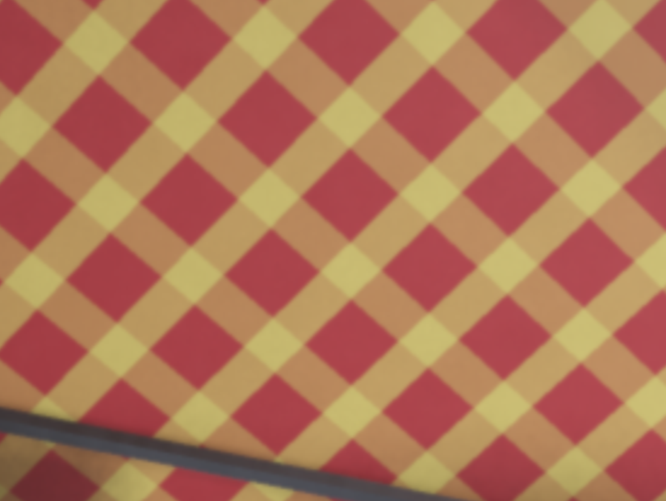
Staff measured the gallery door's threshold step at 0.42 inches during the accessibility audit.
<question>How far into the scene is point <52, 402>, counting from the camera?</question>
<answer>5.5 inches.</answer>
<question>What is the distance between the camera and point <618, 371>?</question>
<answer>5.6 inches.</answer>
